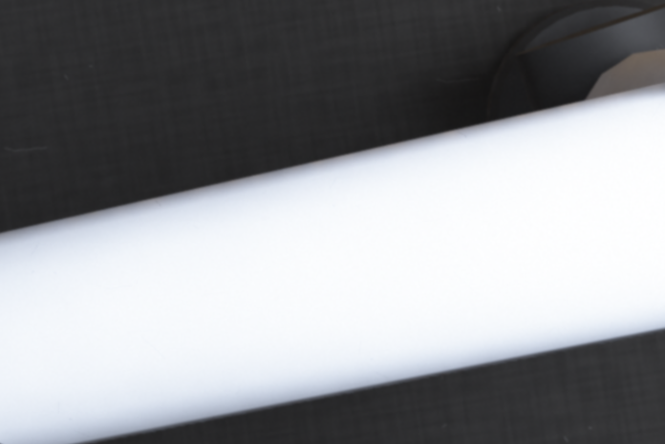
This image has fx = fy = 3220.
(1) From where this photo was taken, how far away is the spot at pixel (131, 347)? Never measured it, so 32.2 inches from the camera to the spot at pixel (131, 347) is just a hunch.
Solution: I'd say 40.4 inches.
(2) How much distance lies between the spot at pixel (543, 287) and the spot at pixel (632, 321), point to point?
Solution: About 1.2 inches, straight-line.
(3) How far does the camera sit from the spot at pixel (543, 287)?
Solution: Close to 38.5 inches.
